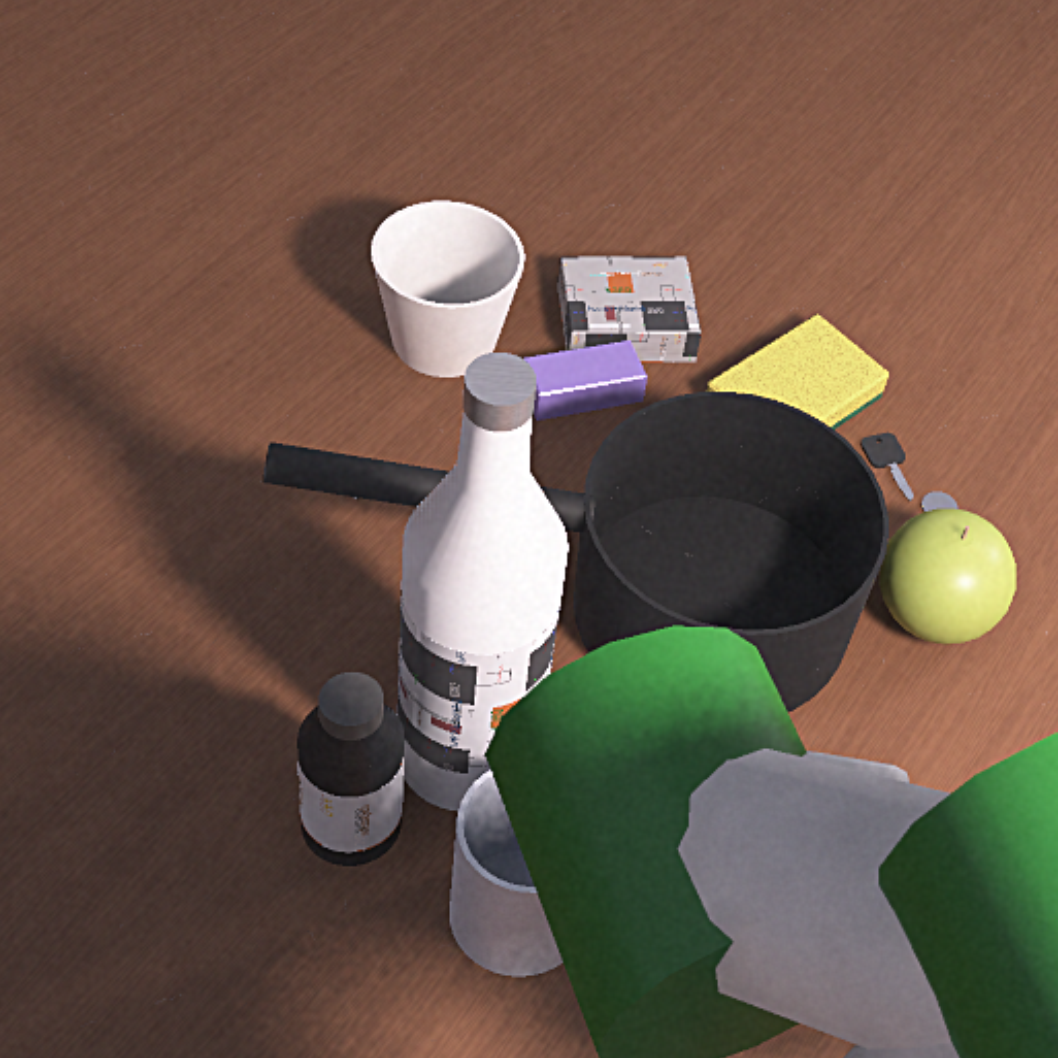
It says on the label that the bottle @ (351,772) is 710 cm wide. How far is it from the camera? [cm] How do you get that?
710 cm can't be right, so I'll go by the picture.
True size ≈ 4.8 cm
Opposite edges: (300, 769), (403, 769)
Size in pixels = 403 − 300 = 103 px
Focal length ≈ 1880 px
Depth = focal length × true size ÷ size in pixels = 1880 × 4.8 ÷ 103 = 87.6 cm
